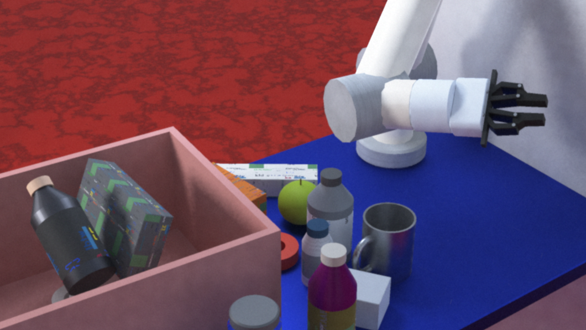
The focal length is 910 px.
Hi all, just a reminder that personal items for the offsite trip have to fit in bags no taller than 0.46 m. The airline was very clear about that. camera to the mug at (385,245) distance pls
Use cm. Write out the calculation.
Physical span: about 7.6 cm
Opposite edges: (362, 235), (413, 248)
Apparent span = sqrt((413 - 362)^2 + (248 - 235)^2) = 53 px
Depth = focal length * physical span / apparent span = 910 * 7.6 / 53 = 130.5 cm
